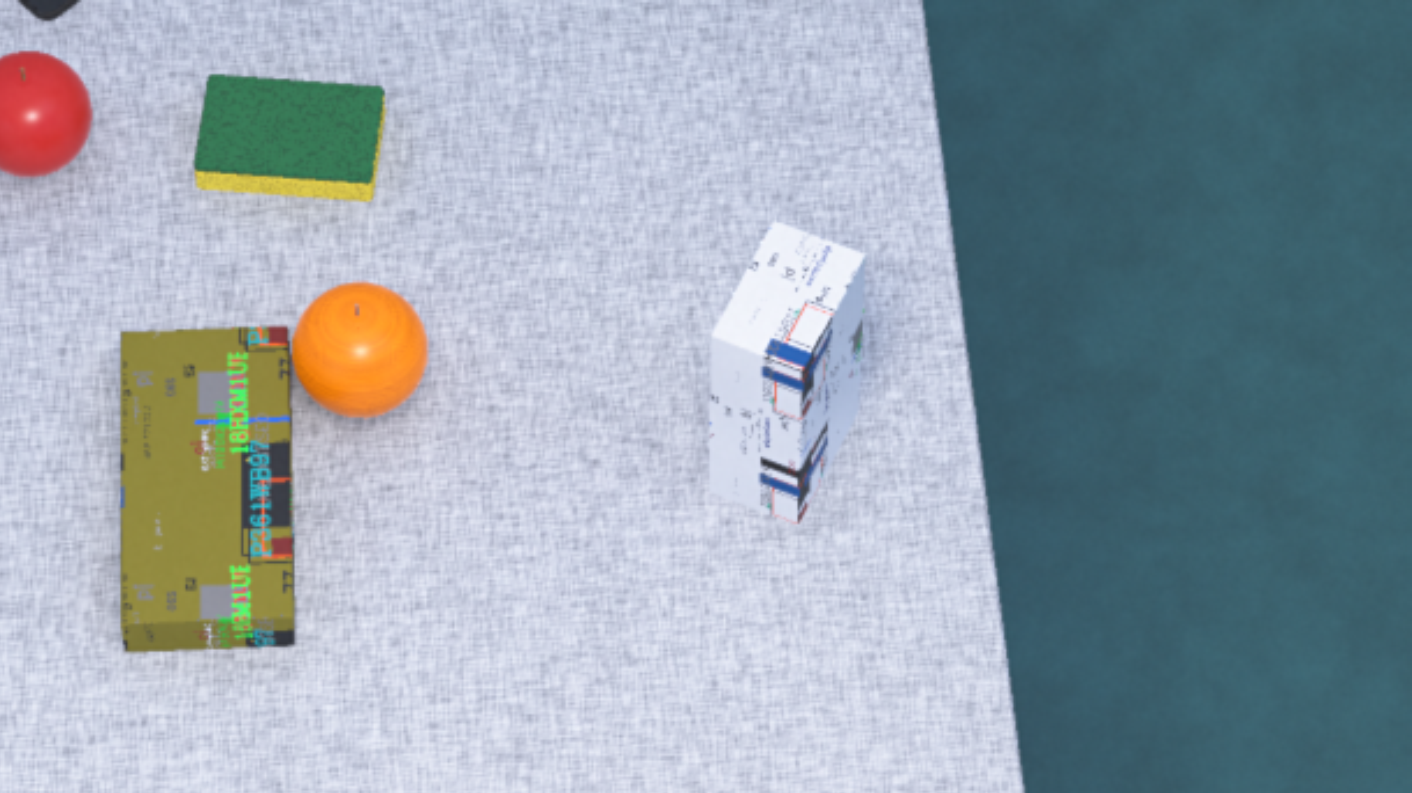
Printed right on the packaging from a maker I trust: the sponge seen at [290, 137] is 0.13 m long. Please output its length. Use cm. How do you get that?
Real size = 13.0 cm, as given
No estimate is needed, so the answer is 13.0 cm.
